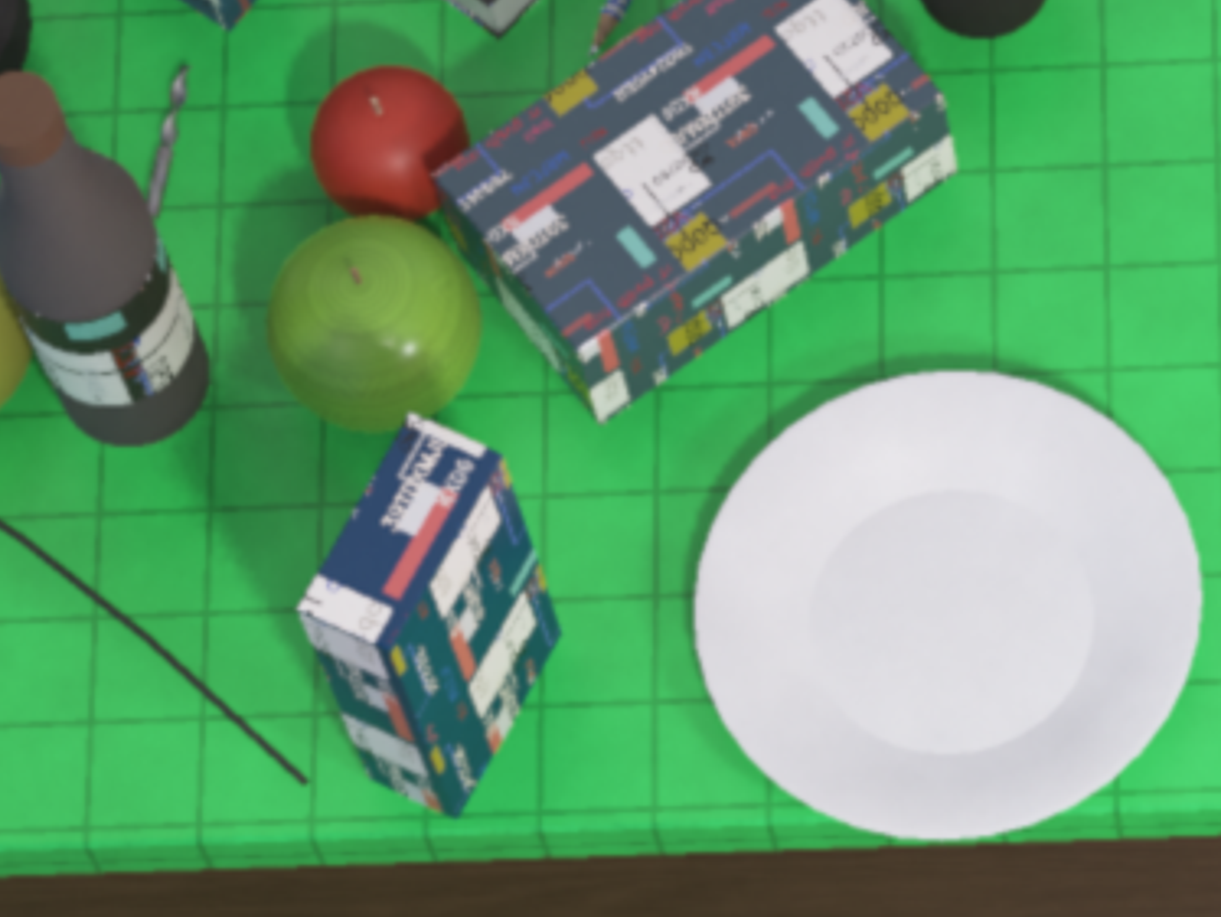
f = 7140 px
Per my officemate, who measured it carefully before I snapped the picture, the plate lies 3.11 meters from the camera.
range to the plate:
3.11 meters
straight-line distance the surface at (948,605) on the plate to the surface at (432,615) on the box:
0.27 meters
